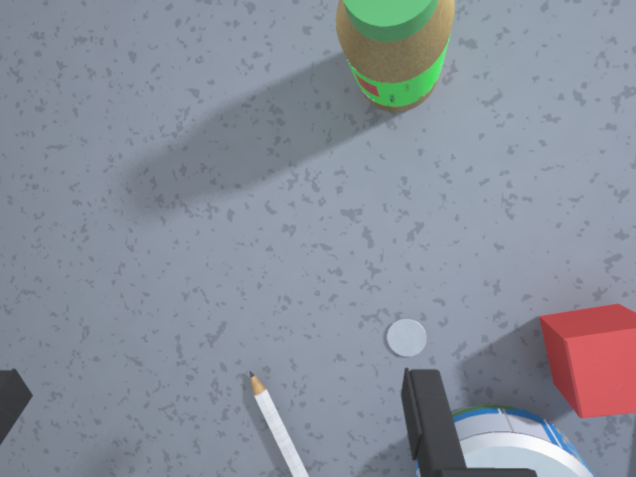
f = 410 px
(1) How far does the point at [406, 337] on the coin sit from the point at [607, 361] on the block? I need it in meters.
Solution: Around 0.089 metres
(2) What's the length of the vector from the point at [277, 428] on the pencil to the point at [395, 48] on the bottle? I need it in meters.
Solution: Around 0.208 metres
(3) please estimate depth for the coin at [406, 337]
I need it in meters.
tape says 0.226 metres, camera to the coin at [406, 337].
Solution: 0.226 metres
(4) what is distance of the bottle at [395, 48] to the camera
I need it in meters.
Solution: Around 0.137 metres
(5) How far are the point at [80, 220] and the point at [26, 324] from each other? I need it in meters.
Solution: Around 0.087 metres
